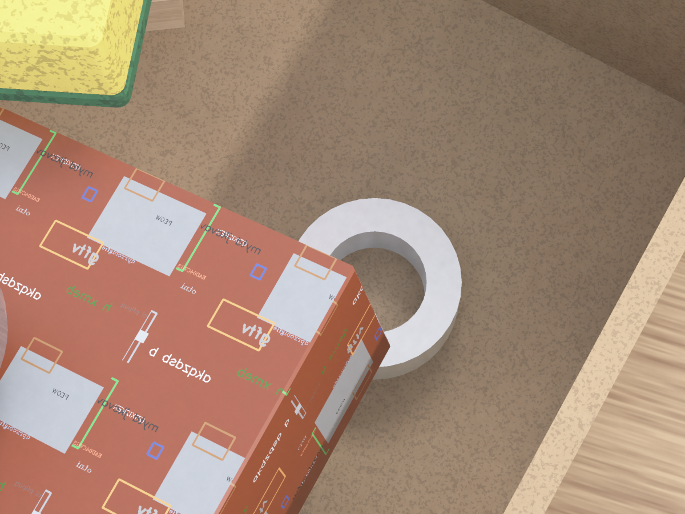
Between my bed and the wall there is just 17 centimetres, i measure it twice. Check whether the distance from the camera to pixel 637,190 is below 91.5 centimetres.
Yes.
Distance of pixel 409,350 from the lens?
Approx. 58.5 centimetres.
